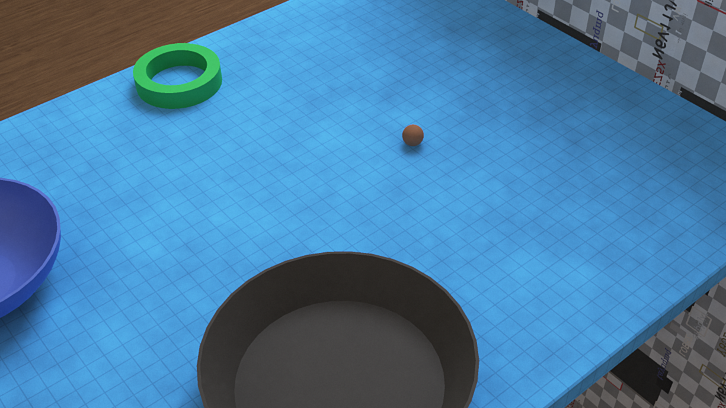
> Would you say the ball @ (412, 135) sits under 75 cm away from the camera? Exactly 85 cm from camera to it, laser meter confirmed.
no
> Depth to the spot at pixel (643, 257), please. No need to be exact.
approximately 75 cm
